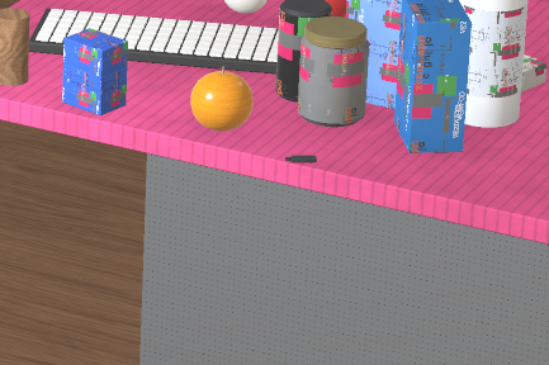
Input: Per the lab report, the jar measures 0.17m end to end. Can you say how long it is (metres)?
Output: 0.17 m
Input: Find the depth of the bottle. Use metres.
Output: approximately 5.64 m
